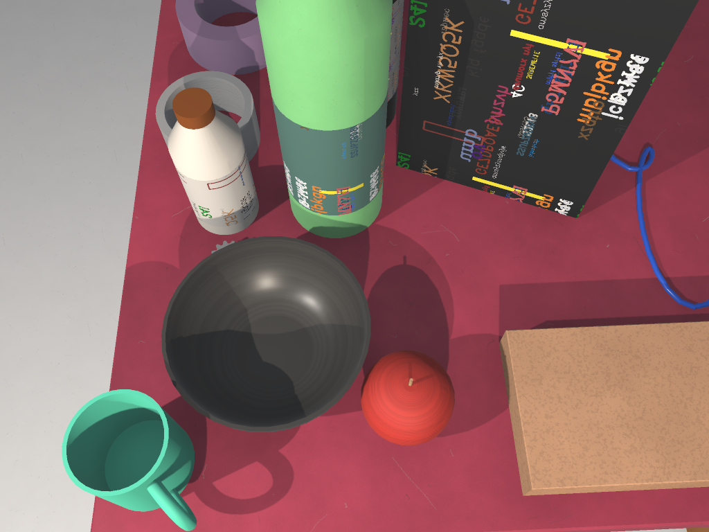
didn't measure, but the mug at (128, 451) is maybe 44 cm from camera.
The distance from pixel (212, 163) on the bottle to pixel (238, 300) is 12.1 cm.
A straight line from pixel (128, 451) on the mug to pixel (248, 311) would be 14.7 cm long.
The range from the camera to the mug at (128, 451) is 51.4 cm.
